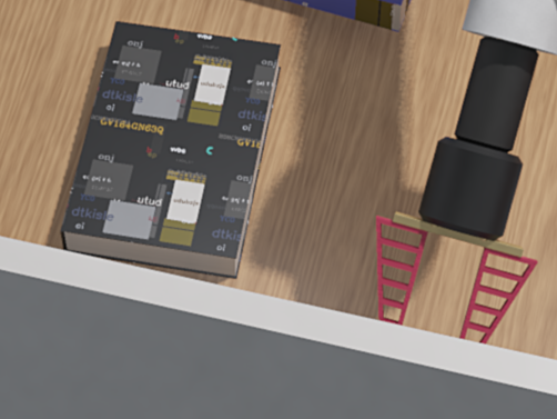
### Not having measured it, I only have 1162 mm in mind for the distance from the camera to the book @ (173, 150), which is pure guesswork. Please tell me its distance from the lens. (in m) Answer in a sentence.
The z-distance from the camera to the book @ (173, 150) is 1.617 m.

